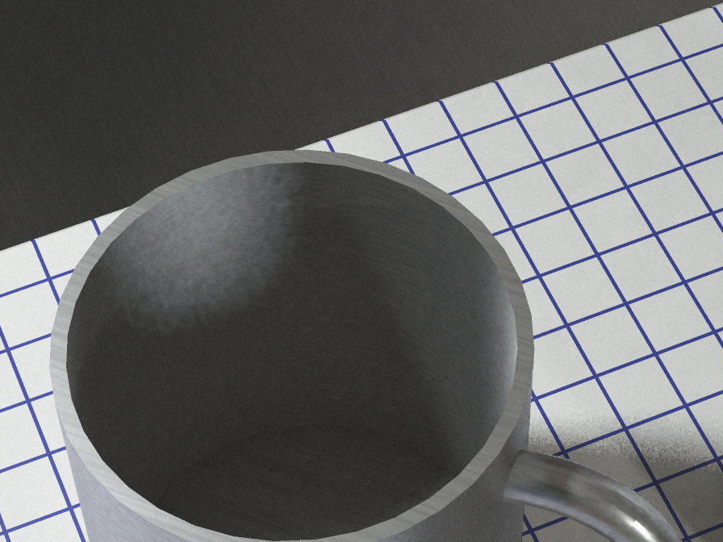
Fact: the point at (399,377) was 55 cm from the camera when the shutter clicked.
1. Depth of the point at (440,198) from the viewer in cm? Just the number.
48.5
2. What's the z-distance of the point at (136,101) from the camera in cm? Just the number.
165.5
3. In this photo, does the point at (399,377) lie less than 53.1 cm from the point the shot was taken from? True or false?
False
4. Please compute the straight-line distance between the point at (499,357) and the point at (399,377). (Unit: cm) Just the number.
5.7
